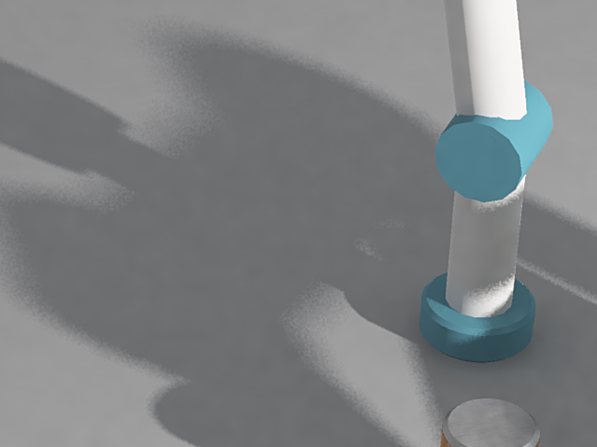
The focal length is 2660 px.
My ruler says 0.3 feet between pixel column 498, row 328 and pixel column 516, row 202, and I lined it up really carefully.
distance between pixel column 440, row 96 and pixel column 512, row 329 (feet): 1.1
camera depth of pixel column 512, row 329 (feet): 5.9
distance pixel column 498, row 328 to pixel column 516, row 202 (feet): 0.3
